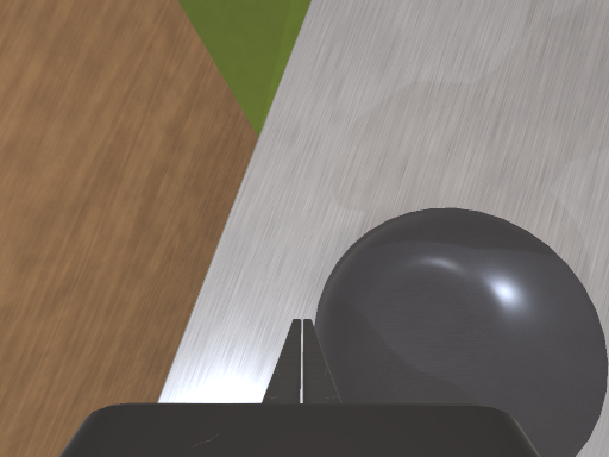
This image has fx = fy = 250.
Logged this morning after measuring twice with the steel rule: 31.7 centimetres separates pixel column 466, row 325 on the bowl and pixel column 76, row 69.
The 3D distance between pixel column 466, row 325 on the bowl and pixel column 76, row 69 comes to 31.7 centimetres.
